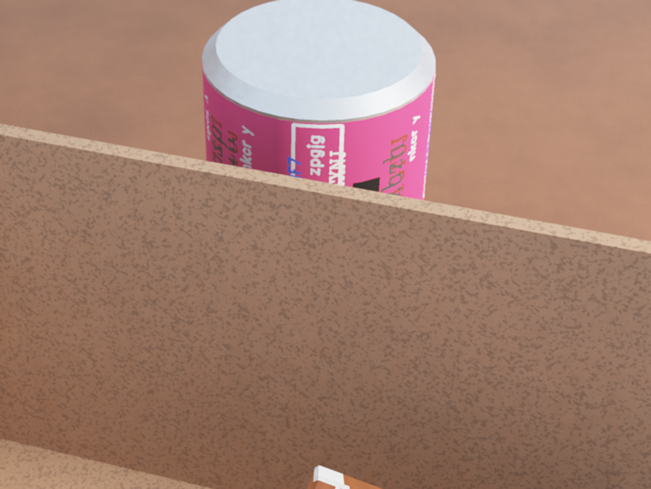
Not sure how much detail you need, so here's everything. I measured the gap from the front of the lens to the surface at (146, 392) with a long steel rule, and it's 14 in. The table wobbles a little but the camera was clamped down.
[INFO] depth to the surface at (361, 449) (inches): 13.6
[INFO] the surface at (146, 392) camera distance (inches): 14
